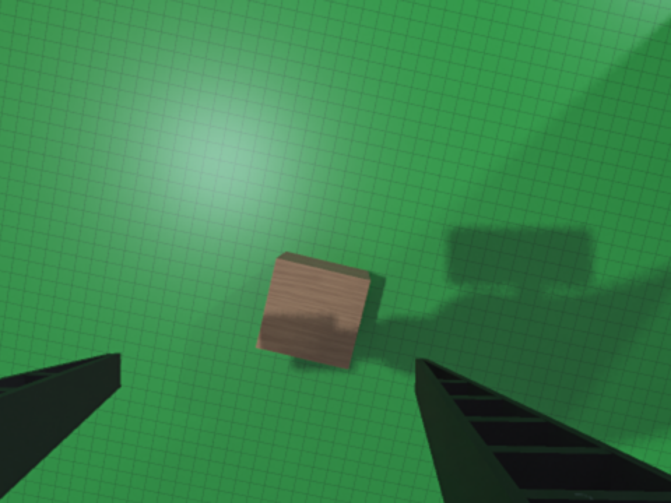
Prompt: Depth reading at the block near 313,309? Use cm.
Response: ~23.4 cm

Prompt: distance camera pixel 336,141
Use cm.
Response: ~26 cm

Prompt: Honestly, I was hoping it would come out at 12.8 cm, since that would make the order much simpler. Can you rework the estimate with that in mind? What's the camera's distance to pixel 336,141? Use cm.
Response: ~26 cm

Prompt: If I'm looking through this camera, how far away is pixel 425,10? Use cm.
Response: ~25.1 cm

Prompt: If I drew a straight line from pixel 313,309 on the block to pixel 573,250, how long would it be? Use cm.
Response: ~14.9 cm

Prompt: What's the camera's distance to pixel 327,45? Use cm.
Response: ~25.5 cm

